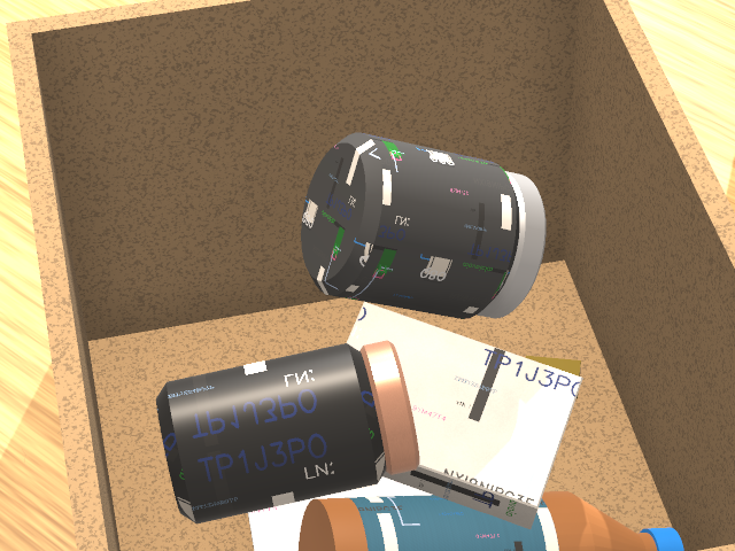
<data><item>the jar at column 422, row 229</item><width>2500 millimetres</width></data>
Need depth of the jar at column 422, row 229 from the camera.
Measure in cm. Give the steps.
2500 millimetres can't be right, so I'll go by the picture.
Real size ≈ 7.8 cm
Endpoints: (409, 309), (438, 149)
Apparent size = √((438 - 409)² + (309 - 149)²) = 163 px
Focal length ≈ 2050 px
Distance from the camera = focal length · real size / apparent size = 2050 · 7.8 / 163 = 98.1 cm
